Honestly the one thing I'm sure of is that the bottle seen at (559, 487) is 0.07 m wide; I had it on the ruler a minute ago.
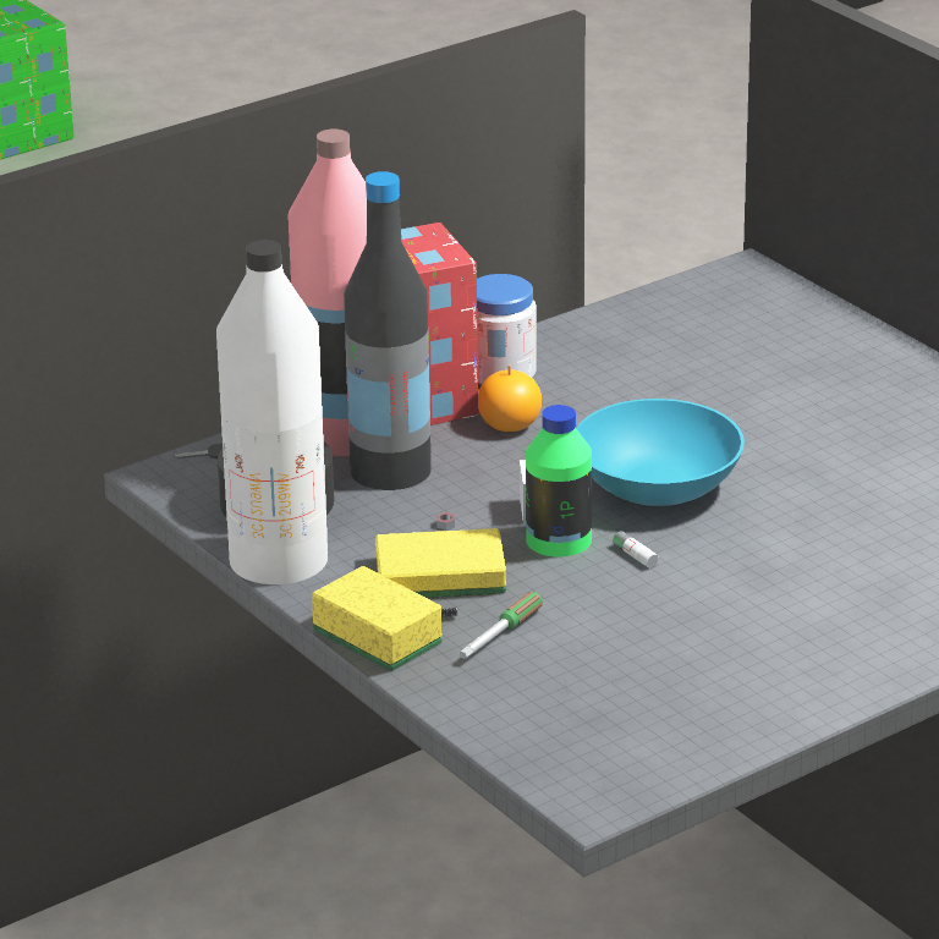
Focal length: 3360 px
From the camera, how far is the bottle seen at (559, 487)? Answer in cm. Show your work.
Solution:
Real size: about 7.0 cm (as stated)
Edges: (526, 480), (591, 480)
Size in the image = 591 - 526 = 65 px
Distance from the camera = focal length * real size / size in the image = 3360 * 7.0 / 65 = 361.8 cm
